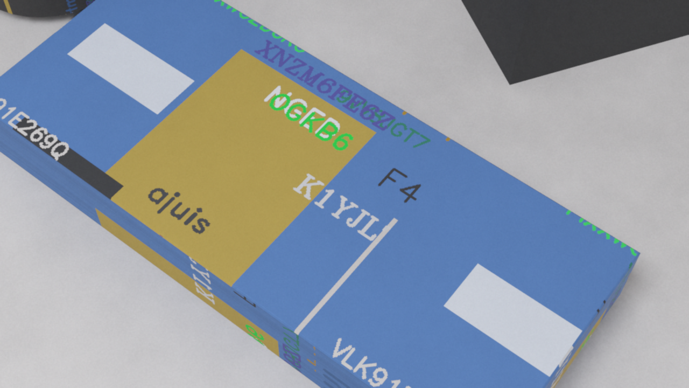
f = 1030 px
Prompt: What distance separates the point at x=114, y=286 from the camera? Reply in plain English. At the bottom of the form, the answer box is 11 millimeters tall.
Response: Somewhere near 414 millimeters.

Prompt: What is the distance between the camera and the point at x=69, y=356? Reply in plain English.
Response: The depth is 397 millimeters.

